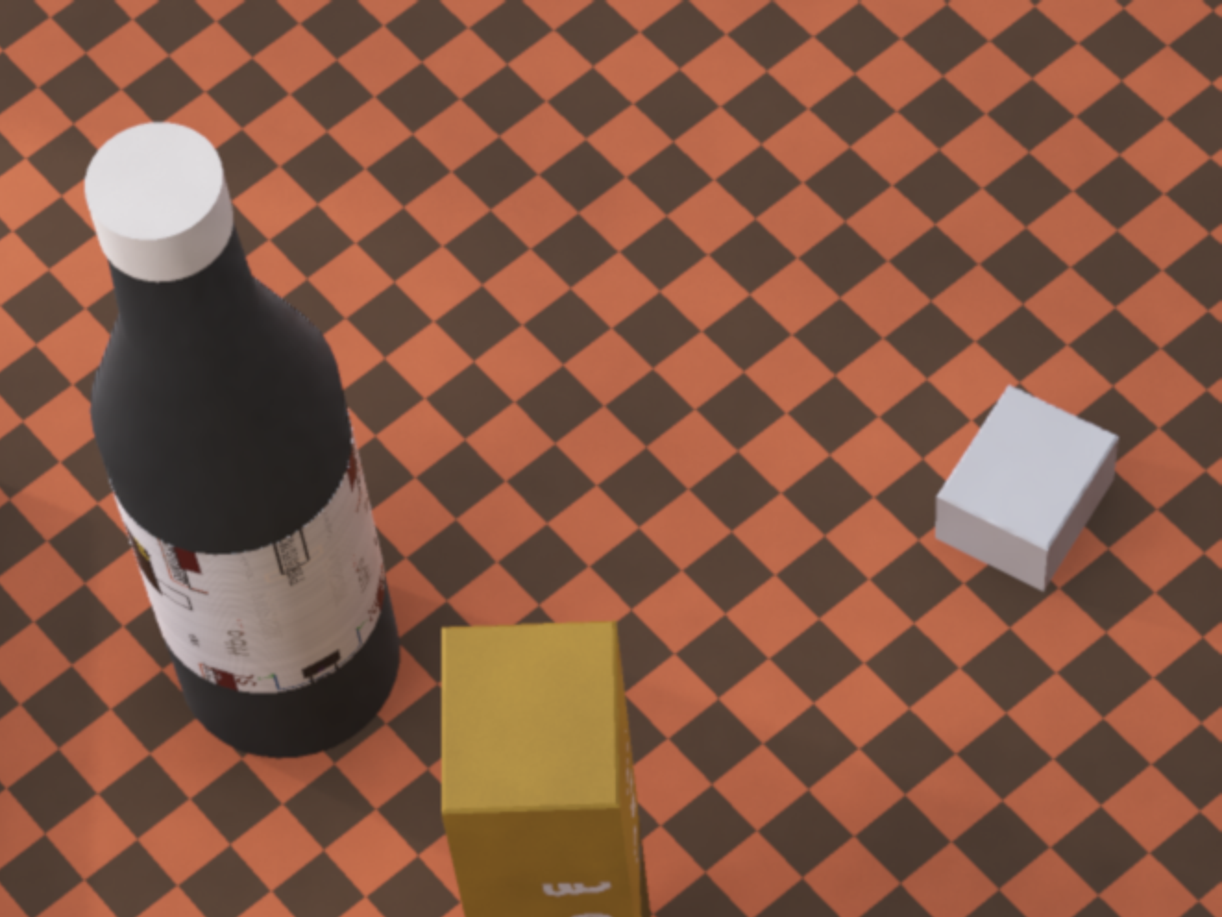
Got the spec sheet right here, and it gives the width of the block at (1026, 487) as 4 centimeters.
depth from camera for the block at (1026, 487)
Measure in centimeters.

116.3 centimetres.

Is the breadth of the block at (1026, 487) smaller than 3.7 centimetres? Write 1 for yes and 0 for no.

0

